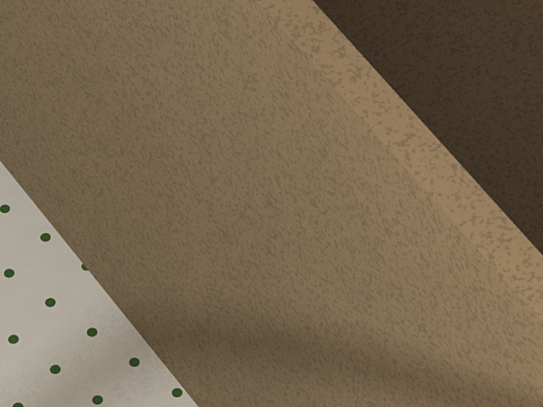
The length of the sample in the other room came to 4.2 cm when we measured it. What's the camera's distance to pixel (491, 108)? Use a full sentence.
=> Relative to the camera, pixel (491, 108) sits at a depth of 96.5 cm.
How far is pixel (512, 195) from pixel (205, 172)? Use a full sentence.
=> In the real scene, pixel (512, 195) and pixel (205, 172) are separated by 16.6 cm, point to point.
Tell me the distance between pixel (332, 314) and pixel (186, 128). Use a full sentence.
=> A string stretched from pixel (332, 314) to pixel (186, 128) would measure 6 cm.
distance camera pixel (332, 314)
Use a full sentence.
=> The range from the camera to pixel (332, 314) is 77.7 cm.
